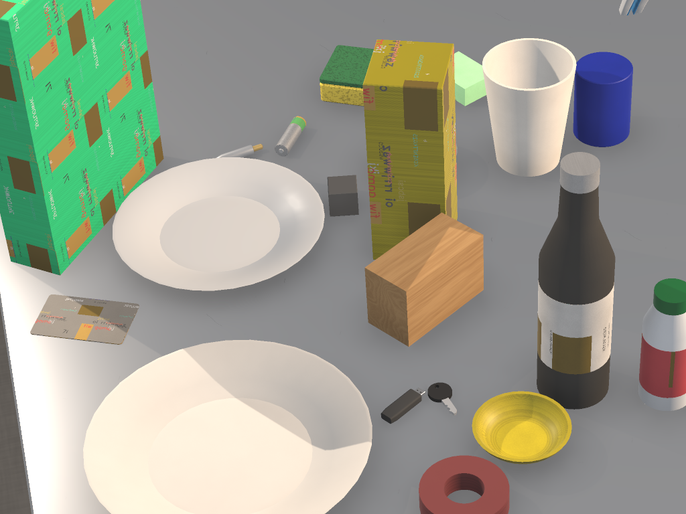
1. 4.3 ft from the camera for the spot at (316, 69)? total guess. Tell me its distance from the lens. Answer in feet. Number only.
6.3
